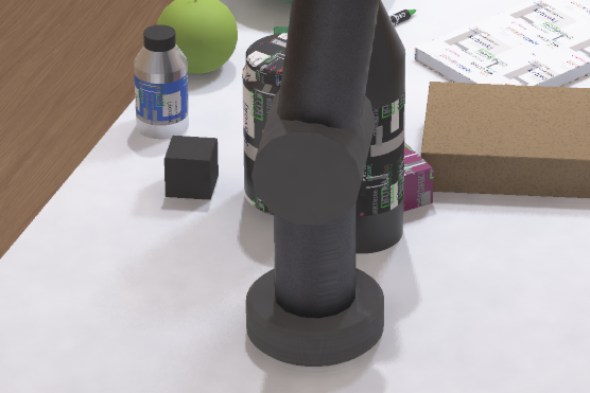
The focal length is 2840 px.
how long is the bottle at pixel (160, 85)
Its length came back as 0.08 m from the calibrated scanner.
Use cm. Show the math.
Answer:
Real size: about 8.0 cm (from the question)
There's nothing to calculate: the length is 8.0 cm.
